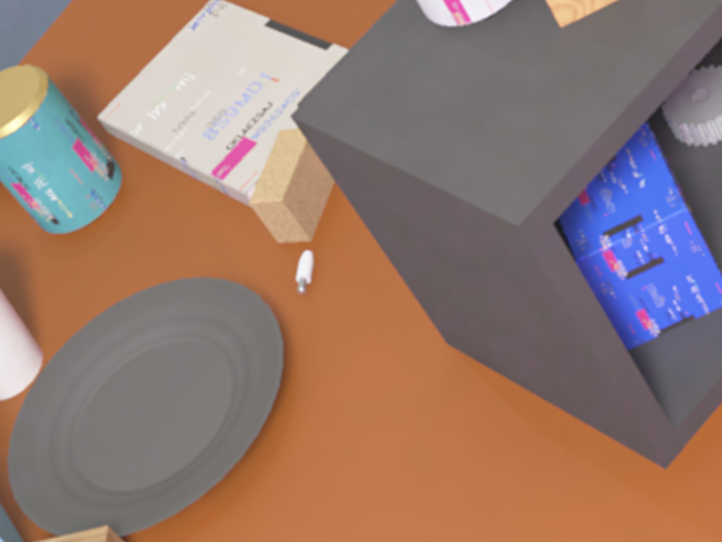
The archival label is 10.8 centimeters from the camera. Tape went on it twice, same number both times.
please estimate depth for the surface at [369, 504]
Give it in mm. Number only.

1105

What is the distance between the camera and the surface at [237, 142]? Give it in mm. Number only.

1349

